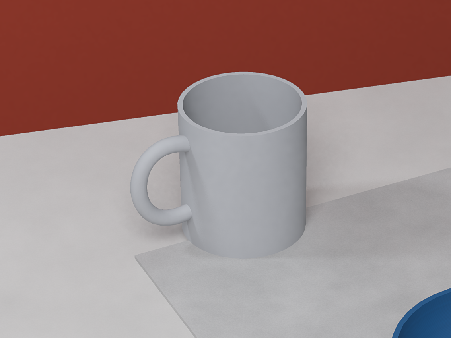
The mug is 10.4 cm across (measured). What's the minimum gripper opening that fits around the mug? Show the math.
Actual size = 10.4 cm, as given
There's nothing to calculate: the width is 10.4 cm.
